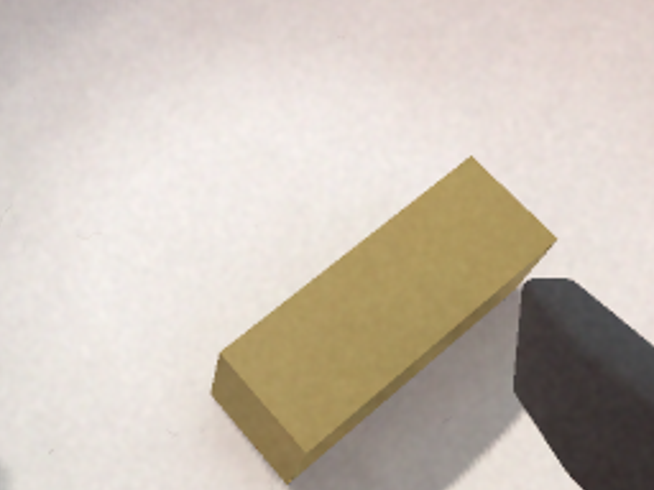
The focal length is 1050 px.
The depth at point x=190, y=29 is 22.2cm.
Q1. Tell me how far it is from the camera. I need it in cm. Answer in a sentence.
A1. The answer is 22.2cm.

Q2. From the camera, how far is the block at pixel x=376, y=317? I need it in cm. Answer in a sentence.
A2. It's 18.2cm away.

